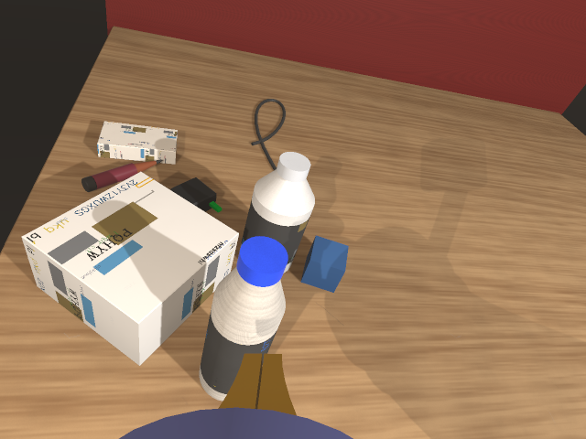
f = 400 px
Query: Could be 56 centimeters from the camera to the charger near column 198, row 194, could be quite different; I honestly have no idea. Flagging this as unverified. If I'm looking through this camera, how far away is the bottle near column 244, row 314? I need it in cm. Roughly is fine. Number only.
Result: 25
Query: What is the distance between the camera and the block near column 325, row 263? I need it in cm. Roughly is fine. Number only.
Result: 42
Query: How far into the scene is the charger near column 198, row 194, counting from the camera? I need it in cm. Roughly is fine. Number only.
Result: 47
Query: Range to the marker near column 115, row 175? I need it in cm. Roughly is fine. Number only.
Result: 47
